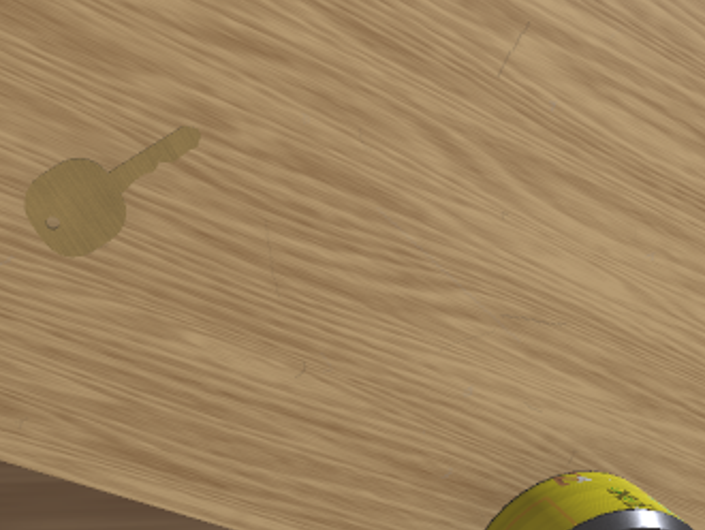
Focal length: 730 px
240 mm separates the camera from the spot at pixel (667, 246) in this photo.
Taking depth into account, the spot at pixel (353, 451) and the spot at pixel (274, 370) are 37 mm apart.
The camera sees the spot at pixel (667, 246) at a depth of 240 mm.
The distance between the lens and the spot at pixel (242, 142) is 189 mm.
